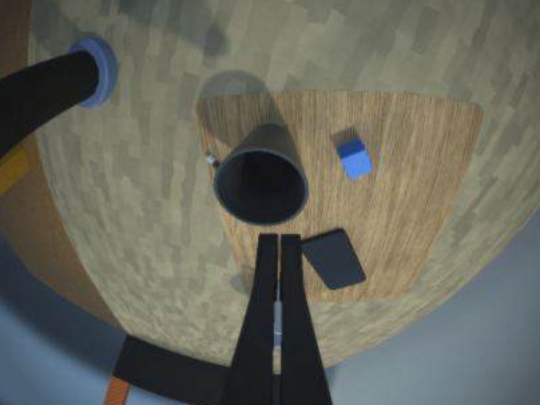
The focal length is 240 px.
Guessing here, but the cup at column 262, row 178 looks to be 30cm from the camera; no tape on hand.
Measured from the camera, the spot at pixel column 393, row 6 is 14cm away.
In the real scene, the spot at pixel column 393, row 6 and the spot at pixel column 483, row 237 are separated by 42cm, point to point.
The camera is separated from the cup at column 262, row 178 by 25cm.
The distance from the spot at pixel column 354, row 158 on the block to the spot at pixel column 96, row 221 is 47cm.
